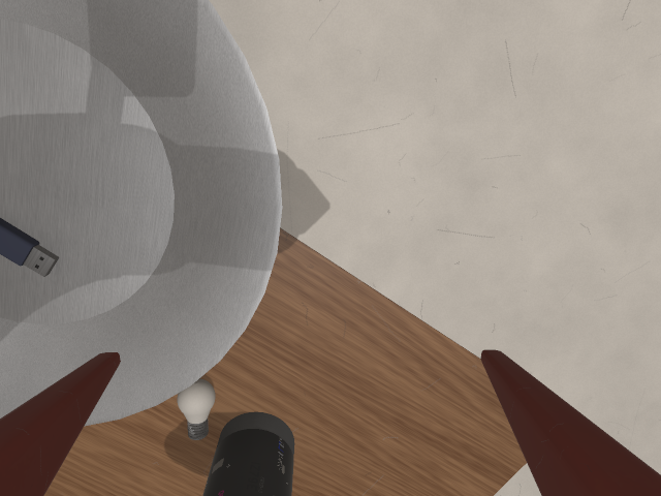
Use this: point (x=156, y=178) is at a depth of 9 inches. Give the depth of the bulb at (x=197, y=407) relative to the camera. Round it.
10 inches
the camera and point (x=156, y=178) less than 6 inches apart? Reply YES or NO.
NO
